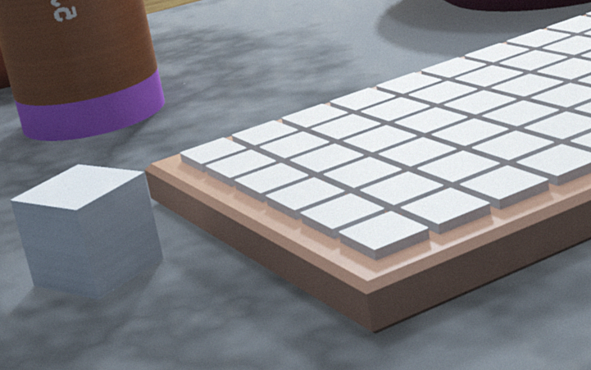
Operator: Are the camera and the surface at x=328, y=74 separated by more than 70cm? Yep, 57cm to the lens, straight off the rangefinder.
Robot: no
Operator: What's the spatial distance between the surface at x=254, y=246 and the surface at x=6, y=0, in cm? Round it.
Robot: 22
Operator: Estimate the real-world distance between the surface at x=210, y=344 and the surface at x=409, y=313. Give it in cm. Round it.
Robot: 6
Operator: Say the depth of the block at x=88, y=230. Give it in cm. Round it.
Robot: 37
